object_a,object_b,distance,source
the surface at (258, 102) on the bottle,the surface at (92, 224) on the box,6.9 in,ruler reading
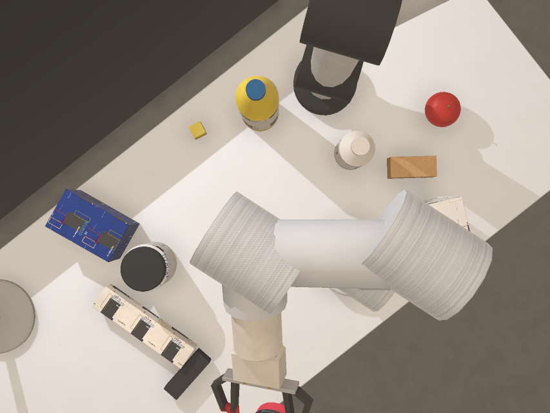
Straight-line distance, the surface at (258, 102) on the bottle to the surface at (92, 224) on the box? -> 6.9 in
